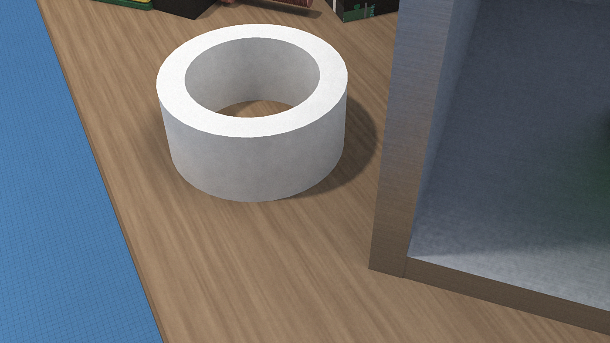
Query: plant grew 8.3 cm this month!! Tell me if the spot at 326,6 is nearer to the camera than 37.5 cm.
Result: no
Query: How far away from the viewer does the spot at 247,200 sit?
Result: 33.7 cm
